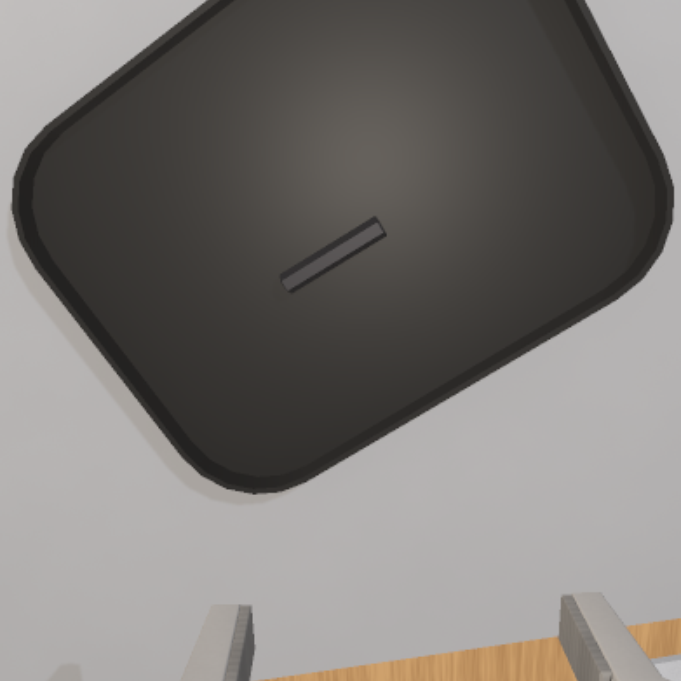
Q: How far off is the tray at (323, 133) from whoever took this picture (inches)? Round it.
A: 10 inches
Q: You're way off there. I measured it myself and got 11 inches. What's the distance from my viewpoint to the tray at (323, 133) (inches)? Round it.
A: 11 inches
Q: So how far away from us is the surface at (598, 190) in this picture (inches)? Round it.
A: 11 inches
